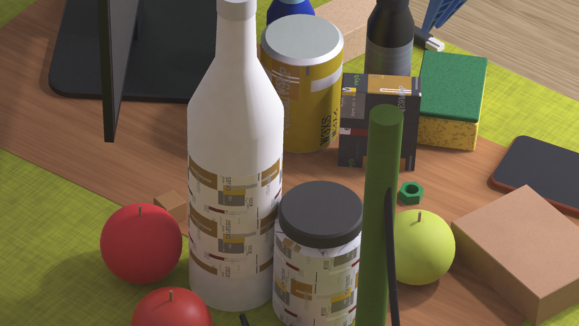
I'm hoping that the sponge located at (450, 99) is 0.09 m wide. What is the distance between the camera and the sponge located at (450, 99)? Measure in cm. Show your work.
Physical size ≈ 5.6 cm
Opposite edges: (421, 96), (481, 104)
Apparent size = √((481 − 421)² + (104 − 96)²) = 61 px
Focal length ≈ 1880 px
Distance = focal length × physical size / apparent size = 1880 × 5.6 / 61 = 172.6 cm
